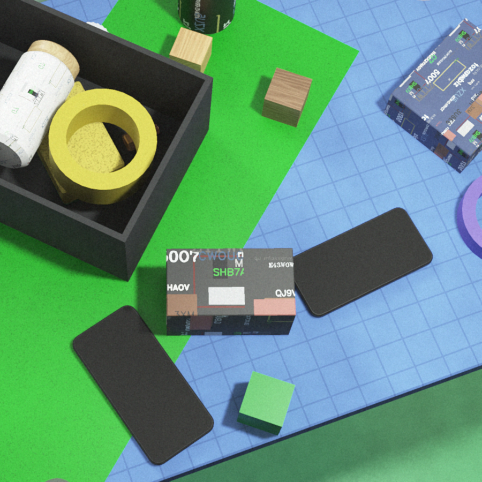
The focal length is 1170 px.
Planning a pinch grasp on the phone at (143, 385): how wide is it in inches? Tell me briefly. It measures about 3in.
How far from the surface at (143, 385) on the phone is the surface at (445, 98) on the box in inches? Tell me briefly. 17.7in
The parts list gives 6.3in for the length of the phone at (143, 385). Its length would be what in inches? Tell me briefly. 6.3in.
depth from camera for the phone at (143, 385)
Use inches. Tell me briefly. That's 47.1in.
